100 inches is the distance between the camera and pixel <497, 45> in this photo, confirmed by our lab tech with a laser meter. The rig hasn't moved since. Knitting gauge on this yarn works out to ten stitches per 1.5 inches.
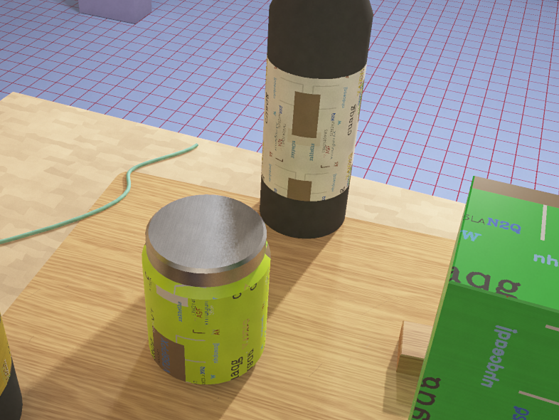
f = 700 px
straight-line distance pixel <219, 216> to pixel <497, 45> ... 91.6 inches.
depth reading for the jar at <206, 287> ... 16.5 inches.
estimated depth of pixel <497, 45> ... 100 inches.
